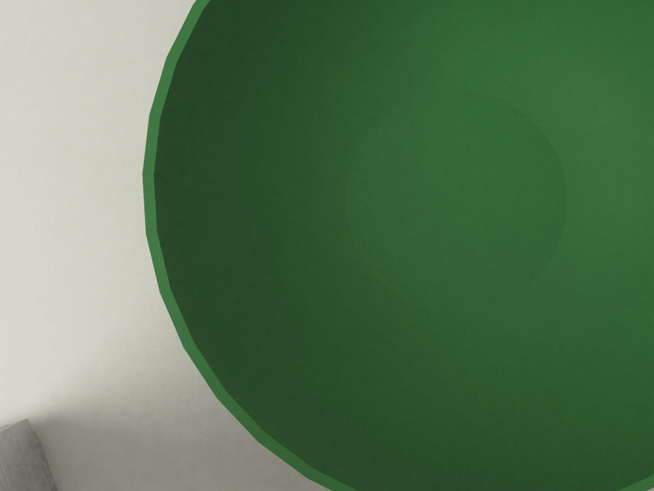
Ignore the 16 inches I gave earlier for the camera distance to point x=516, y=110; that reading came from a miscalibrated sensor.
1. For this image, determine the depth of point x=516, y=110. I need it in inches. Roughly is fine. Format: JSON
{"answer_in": 13}
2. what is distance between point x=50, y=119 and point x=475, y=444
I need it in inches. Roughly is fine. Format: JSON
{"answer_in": 7}
